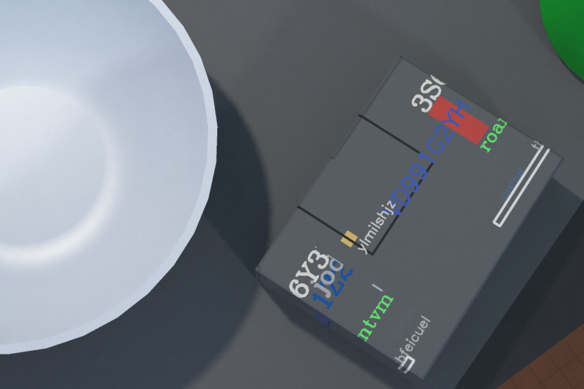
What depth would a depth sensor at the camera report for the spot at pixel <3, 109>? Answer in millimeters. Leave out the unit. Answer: 473
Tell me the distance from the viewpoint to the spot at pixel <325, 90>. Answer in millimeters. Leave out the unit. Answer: 479
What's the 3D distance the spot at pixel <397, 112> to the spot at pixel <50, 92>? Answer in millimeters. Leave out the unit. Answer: 123
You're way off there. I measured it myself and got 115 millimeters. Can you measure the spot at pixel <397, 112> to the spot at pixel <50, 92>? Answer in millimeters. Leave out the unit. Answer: 115
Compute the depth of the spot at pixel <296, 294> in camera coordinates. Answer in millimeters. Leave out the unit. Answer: 409
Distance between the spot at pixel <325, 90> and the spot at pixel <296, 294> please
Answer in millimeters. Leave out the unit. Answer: 76
